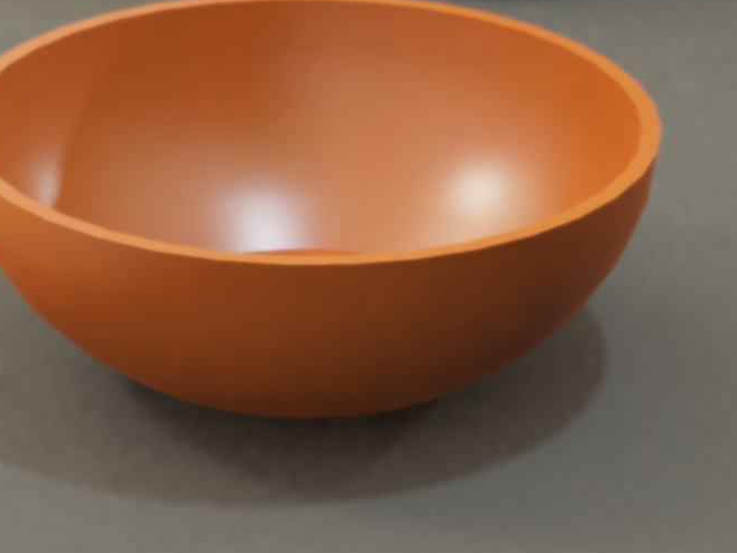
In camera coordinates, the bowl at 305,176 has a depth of 681 millimetres.
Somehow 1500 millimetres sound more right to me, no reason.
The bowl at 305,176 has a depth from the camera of 681 millimetres.
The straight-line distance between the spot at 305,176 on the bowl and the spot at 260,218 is 11 millimetres.
